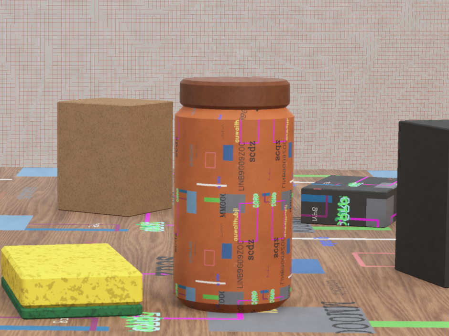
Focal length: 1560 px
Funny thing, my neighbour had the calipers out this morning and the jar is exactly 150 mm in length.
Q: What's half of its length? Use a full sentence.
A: It works out to 75 mm.
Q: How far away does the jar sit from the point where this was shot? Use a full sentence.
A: Along the camera's viewing axis, the jar is 980 mm out.
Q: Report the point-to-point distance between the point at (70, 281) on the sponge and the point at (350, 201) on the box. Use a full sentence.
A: The 3D distance between the point at (70, 281) on the sponge and the point at (350, 201) on the box comes to 464 mm.
